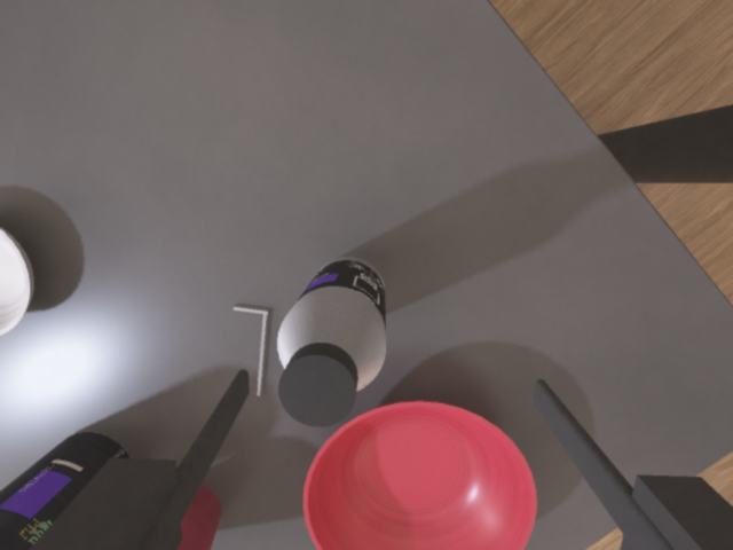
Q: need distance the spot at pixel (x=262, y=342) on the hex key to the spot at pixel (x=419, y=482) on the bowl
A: It comes to 0.167 m.
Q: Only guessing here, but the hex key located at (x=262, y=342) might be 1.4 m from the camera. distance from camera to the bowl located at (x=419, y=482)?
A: That's 0.335 m.
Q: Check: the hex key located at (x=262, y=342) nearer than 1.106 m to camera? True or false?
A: true
